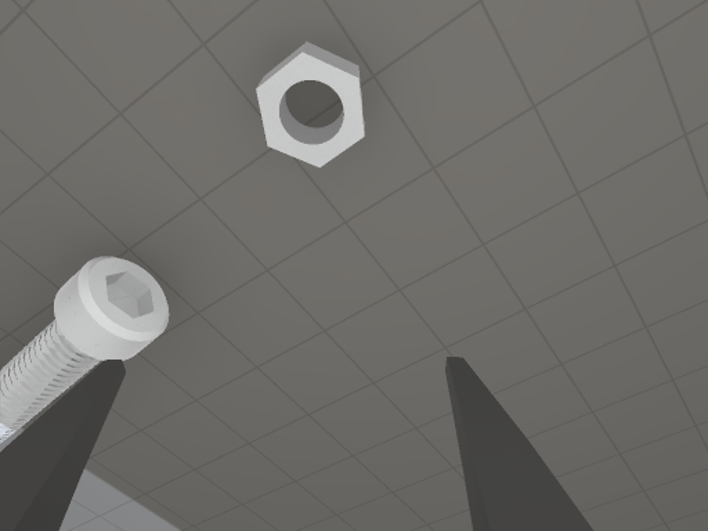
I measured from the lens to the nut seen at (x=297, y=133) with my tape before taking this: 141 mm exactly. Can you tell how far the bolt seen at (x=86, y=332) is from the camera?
about 151 mm
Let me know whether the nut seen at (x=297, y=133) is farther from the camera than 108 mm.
yes
